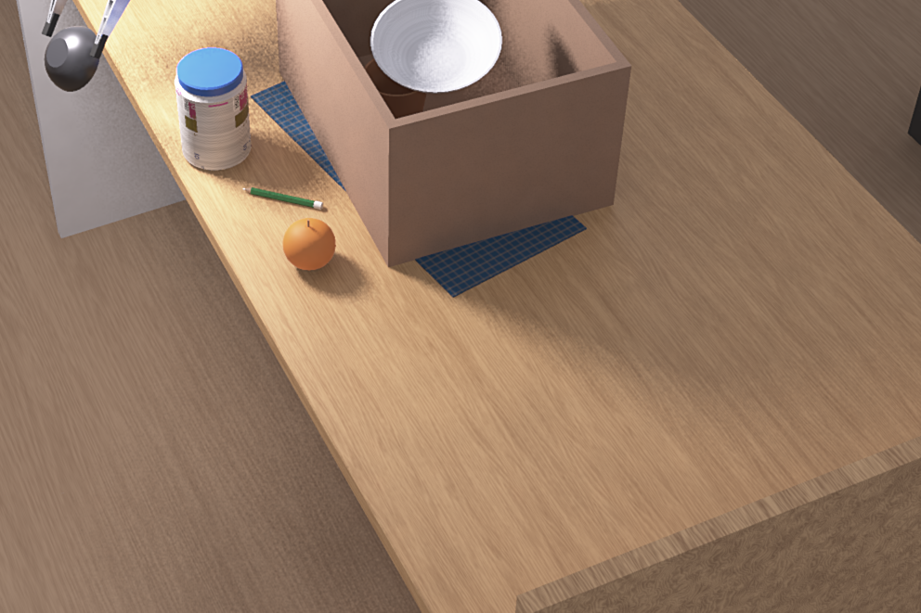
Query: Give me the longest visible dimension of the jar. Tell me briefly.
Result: Looks like 0.15 metres.
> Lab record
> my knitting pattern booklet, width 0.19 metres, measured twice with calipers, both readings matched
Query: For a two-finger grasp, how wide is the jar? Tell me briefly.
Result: 0.09 metres
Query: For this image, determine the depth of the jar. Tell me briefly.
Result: 2.15 metres, roughly.
